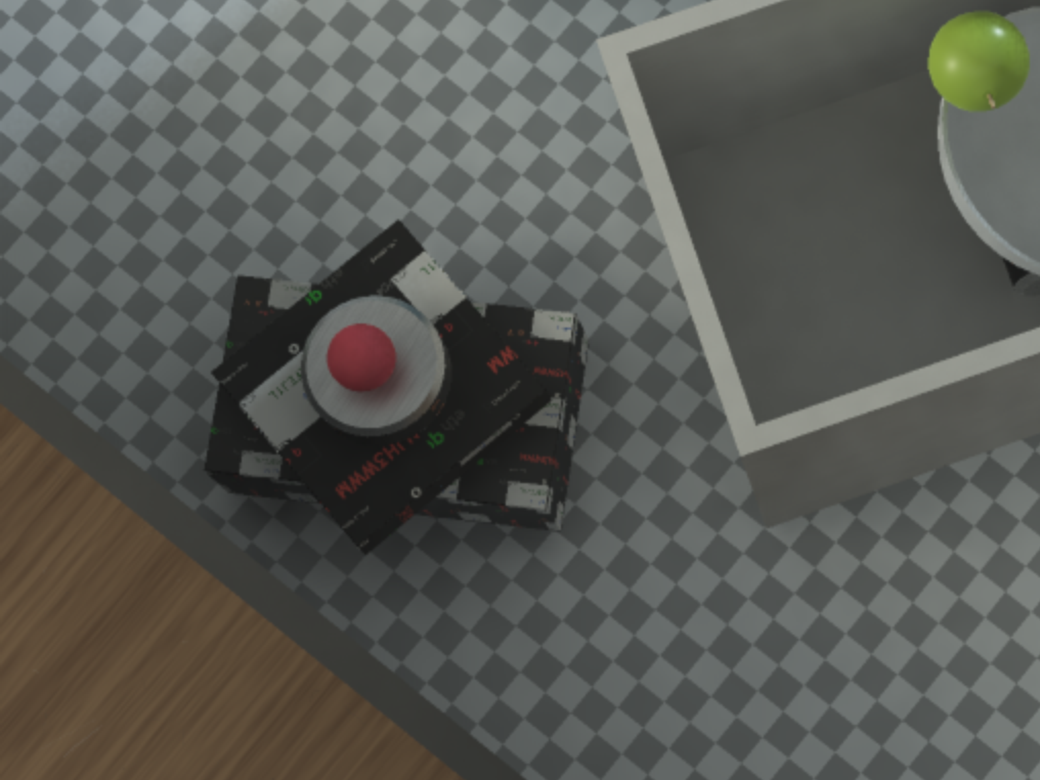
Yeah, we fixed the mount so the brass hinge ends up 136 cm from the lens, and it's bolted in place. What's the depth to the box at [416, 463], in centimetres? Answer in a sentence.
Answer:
The z-distance from the camera to the box at [416, 463] is 211 cm.
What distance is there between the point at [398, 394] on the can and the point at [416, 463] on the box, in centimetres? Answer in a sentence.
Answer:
The point at [398, 394] on the can and the point at [416, 463] on the box are 5 cm apart.
